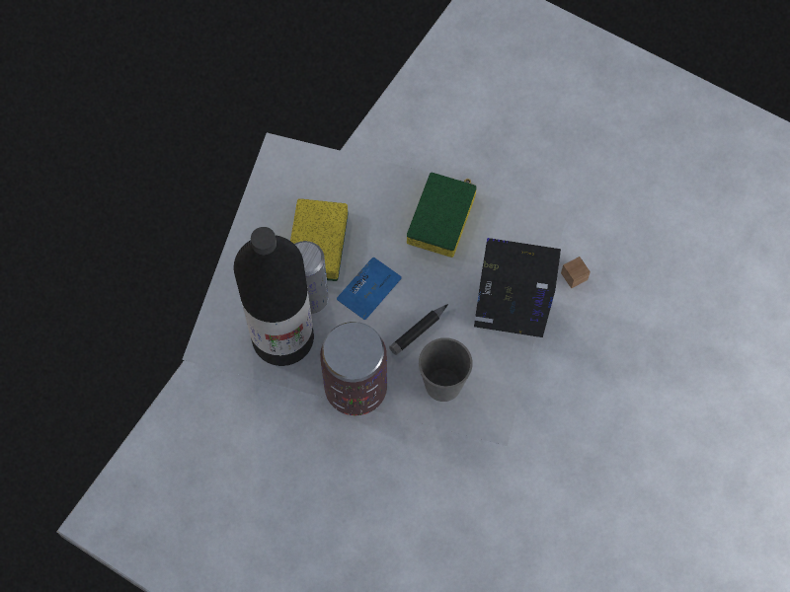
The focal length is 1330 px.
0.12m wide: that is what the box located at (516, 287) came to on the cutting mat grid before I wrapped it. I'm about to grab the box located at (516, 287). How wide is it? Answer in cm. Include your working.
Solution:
Actual span ≈ 12.0 cm, as given
So the width is 12.0 cm.
